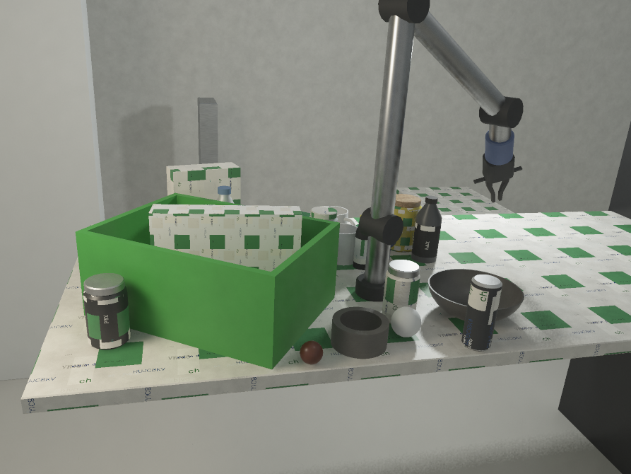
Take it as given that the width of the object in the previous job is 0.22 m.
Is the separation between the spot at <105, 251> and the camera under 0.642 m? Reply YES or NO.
NO.
